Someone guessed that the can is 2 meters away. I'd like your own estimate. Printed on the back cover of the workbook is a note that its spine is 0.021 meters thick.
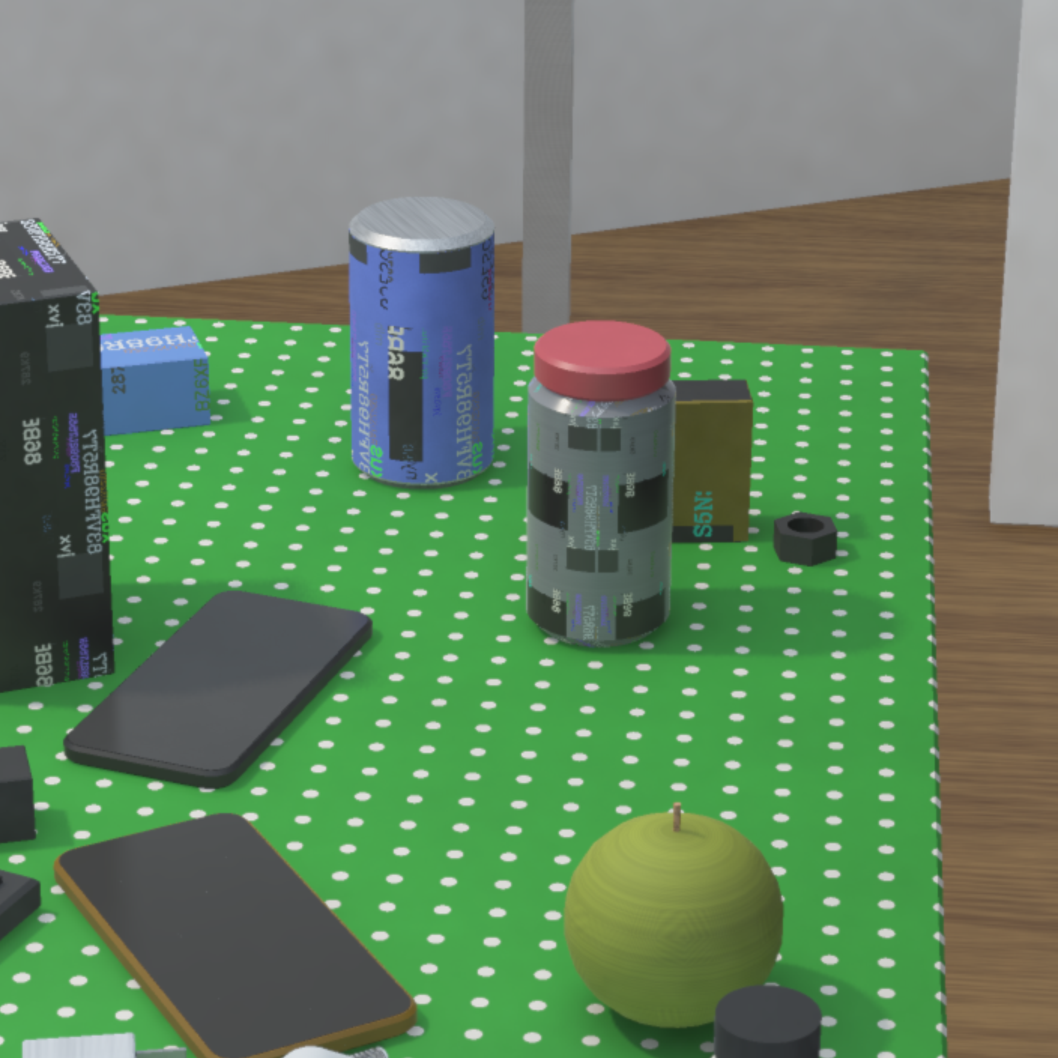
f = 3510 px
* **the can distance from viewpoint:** 1.6 meters
